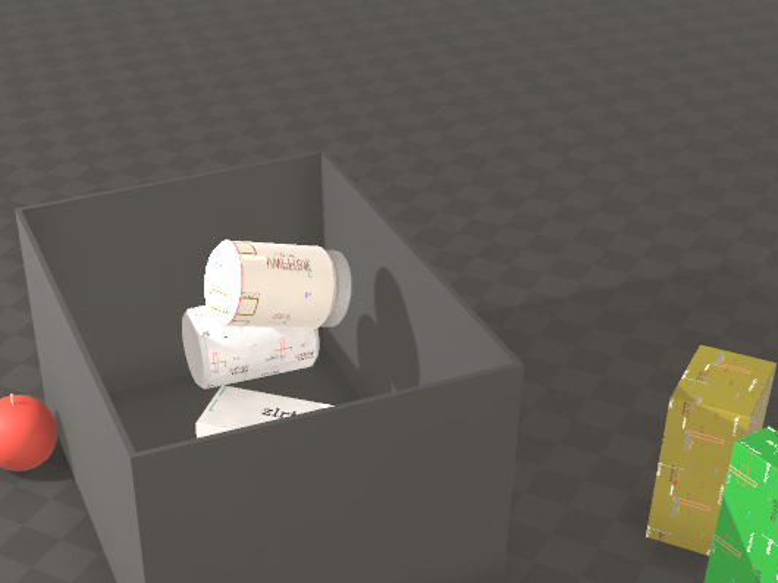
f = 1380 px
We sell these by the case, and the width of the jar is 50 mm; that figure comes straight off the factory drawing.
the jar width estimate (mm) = 50
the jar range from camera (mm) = 836
